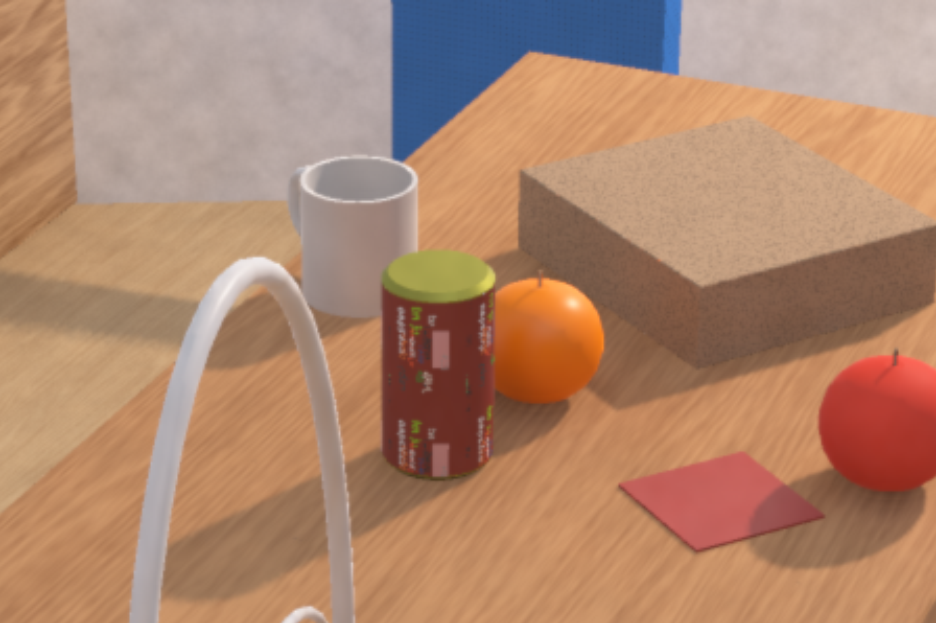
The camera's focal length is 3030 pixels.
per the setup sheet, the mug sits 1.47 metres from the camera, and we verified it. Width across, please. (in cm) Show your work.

Depth = 147.0 cm (as stated)
Endpoints: (301, 237), (416, 237)
Apparent span = 416 - 301 = 115 px
True span = depth * apparent span / focal length = 147.0 * 115 / 3030 = 5.6 cm
